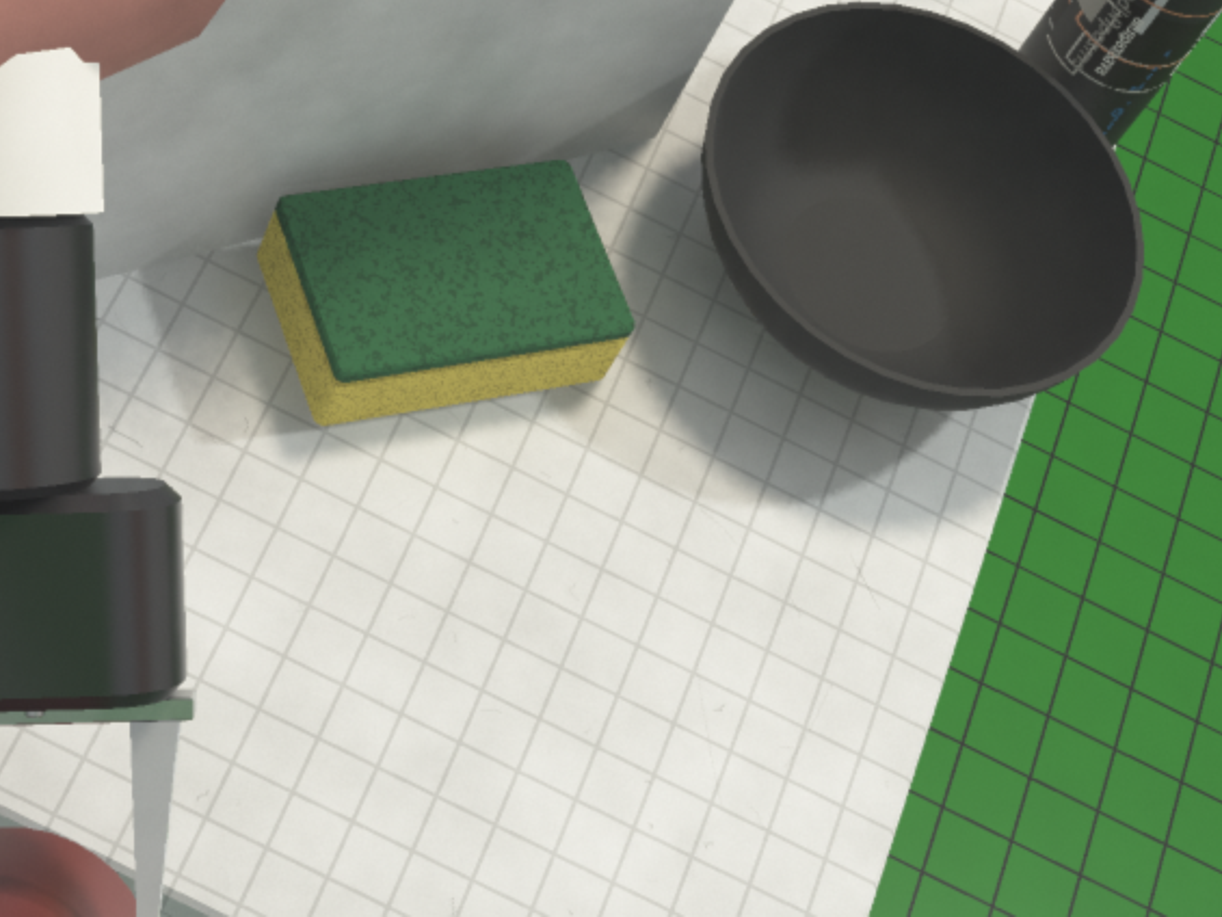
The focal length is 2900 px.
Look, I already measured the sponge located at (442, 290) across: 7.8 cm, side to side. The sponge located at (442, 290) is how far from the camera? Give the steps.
True size ≈ 7.8 cm (from the question)
Edge pixels: (427, 178), (464, 400)
Apparent size = √((464 − 427)² + (400 − 178)²) = 225 px
Distance = focal length × true size / apparent size = 2900 × 7.8 / 225 = 100.5 cm
